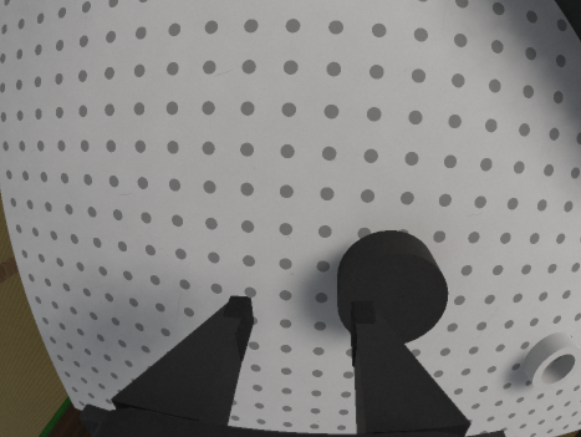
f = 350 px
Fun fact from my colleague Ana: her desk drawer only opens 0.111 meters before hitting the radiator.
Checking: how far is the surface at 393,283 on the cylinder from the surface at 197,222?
Roughly 0.119 meters.
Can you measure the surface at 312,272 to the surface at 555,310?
Roughly 0.184 meters.
